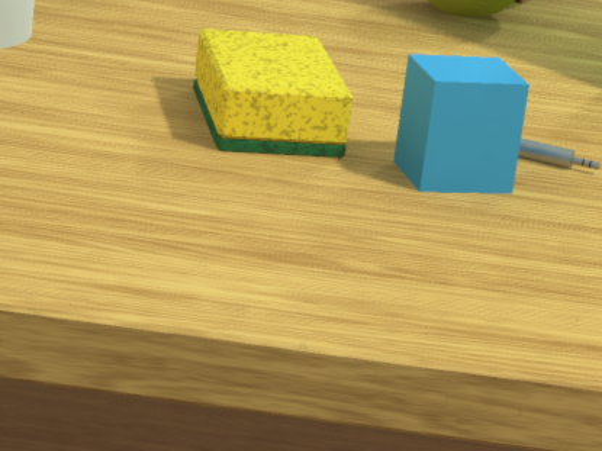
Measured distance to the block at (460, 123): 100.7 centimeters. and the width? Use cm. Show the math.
Distance from the camera ≈ 100.7 cm, as given
Edge pixels: (401, 117), (521, 134)
Apparent size = sqrt((521 - 401)^2 + (134 - 117)^2) = 121 px
Focal length ≈ 2230 px
True size = distance from the camera * apparent size / focal length = 100.7 * 121 / 2230 = 5.5 cm
